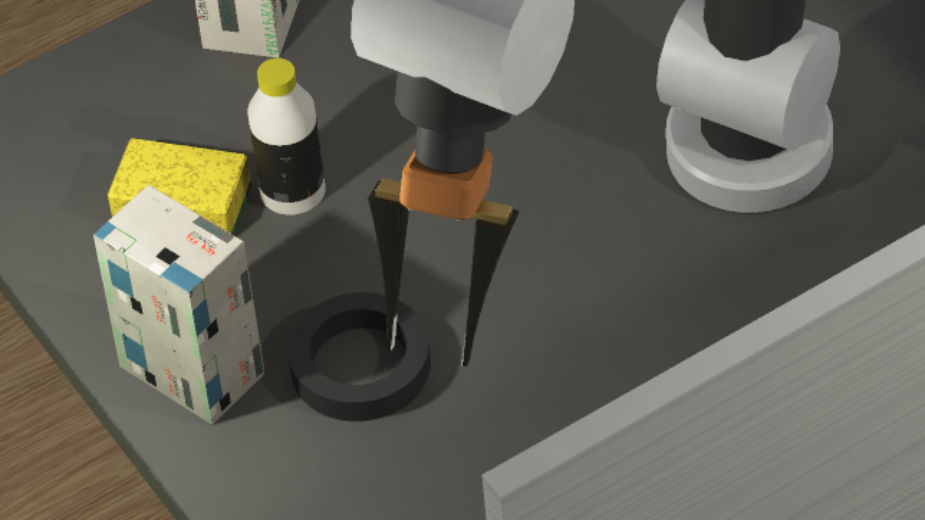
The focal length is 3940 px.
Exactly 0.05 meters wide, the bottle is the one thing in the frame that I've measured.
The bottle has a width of 0.05 meters.
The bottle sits 2.91 meters from the camera.
